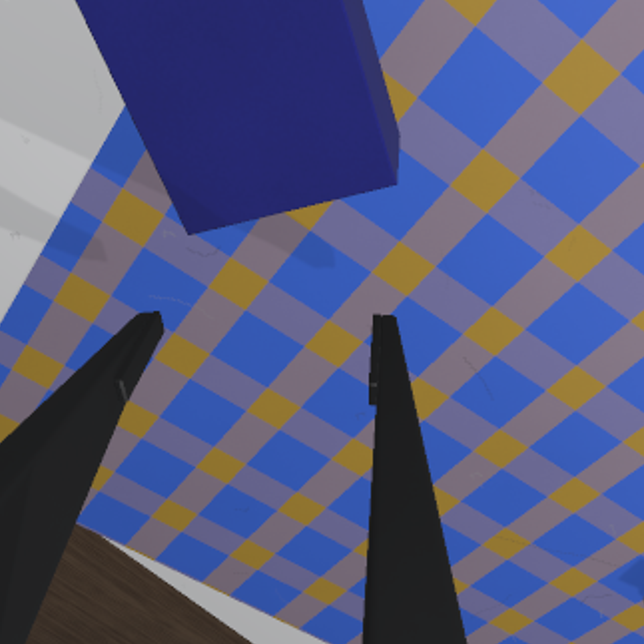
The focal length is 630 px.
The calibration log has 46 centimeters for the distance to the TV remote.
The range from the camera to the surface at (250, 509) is 20 centimeters.
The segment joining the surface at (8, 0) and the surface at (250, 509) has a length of 15 centimeters.
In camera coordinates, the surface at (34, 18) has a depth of 12 centimeters.
